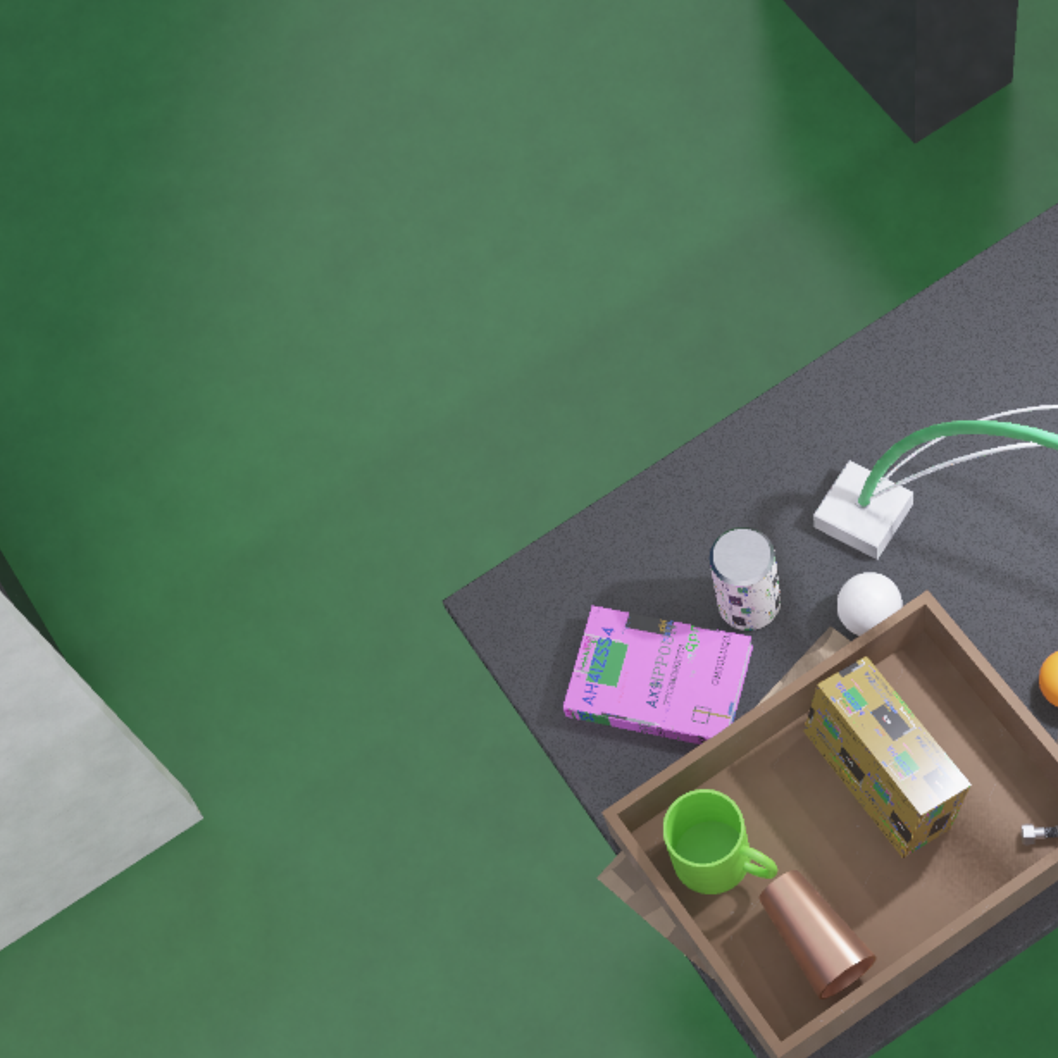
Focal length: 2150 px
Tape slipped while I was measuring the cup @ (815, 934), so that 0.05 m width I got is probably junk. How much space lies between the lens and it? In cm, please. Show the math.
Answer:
Actual size: about 5.5 cm
Opposite edges: (791, 951), (834, 913)
Size in the image = sqrt((834 - 791)^2 + (951 - 913)^2) = 57 px
Depth = focal length * actual size / size in the image = 2150 * 5.5 / 57 = 207.5 cm
